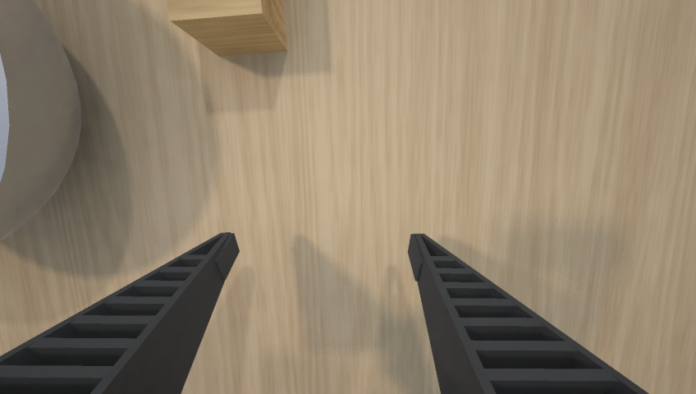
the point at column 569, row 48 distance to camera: 11.6 centimeters
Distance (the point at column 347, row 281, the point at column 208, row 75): 12.2 centimeters
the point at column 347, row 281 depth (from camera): 13.6 centimeters
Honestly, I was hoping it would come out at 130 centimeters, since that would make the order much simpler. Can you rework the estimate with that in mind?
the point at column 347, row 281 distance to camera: 13.6 centimeters
